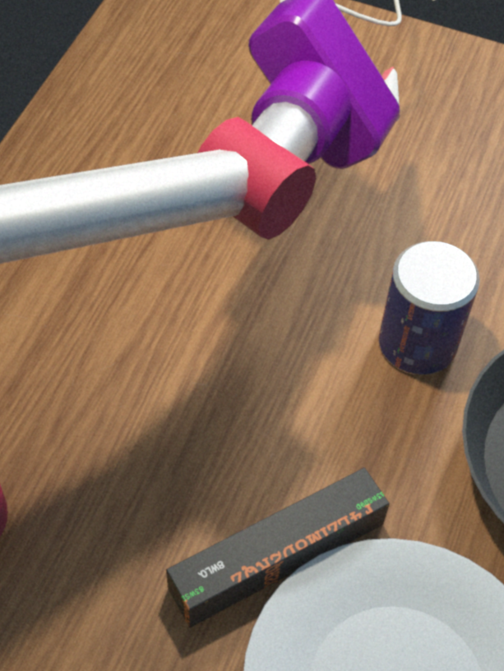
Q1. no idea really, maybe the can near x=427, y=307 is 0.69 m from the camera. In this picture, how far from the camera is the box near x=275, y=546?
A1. approximately 0.9 m

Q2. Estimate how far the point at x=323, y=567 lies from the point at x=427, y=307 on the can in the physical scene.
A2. approximately 0.23 m

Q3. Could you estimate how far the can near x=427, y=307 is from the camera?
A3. approximately 0.95 m

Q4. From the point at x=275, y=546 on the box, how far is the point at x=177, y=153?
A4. approximately 0.47 m

